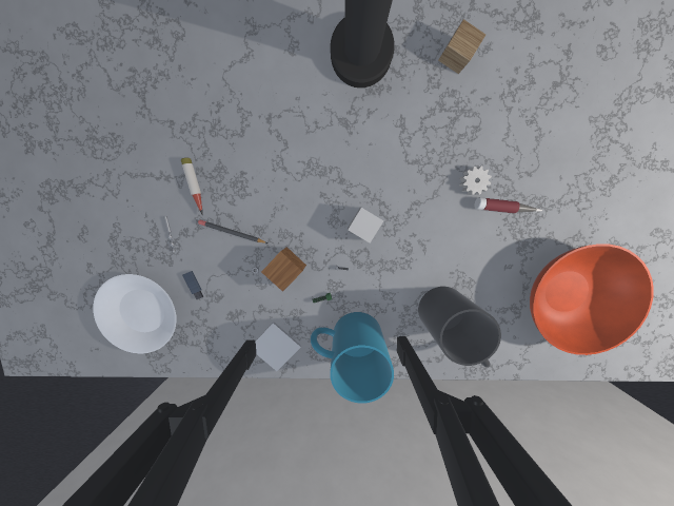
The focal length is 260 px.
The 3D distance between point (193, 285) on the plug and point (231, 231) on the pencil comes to 11.5cm.
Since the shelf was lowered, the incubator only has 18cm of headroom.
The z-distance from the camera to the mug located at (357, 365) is 43.5cm.
